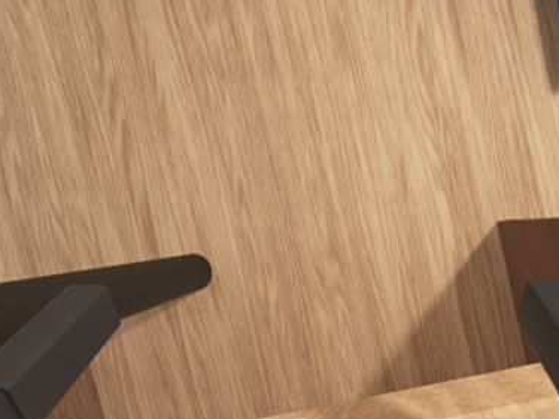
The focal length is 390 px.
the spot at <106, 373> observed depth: 102 centimetres.
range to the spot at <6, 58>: 110.5 centimetres.
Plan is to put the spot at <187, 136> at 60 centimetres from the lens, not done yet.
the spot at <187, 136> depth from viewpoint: 99.7 centimetres.
